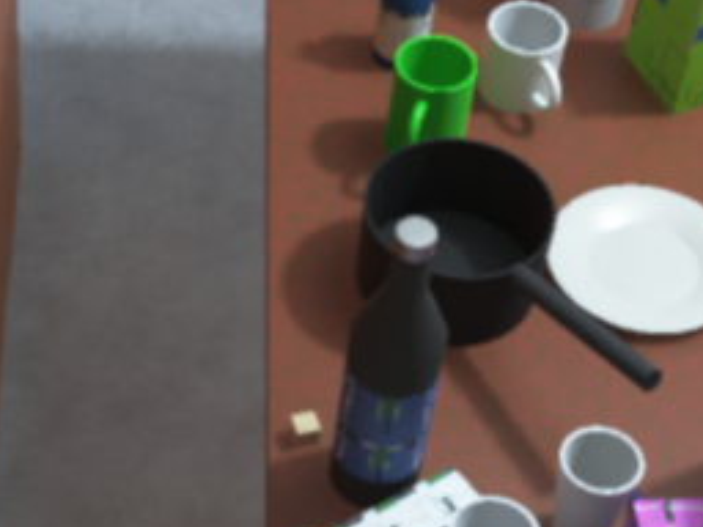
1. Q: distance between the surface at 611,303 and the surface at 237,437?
Roughly 1.01 m.
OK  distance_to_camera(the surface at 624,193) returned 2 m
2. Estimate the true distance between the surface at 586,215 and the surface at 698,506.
Roughly 0.37 m.
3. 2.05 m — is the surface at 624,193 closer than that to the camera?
Yes.
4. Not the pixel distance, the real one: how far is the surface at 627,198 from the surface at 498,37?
Roughly 0.21 m.
